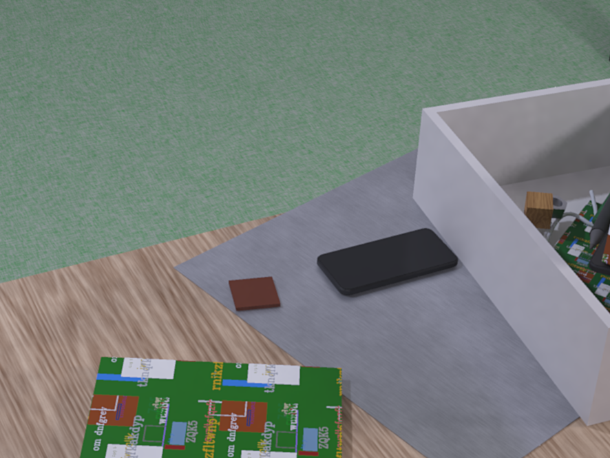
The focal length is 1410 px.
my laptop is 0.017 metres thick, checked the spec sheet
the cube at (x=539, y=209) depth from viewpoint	1.54 metres
